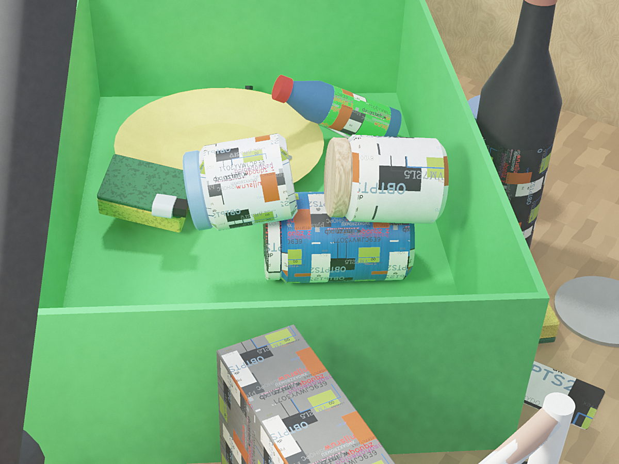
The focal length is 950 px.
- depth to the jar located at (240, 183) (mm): 837
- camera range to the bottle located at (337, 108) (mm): 1097
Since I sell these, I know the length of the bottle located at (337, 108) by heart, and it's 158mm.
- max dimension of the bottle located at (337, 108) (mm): 158
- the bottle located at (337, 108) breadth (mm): 48
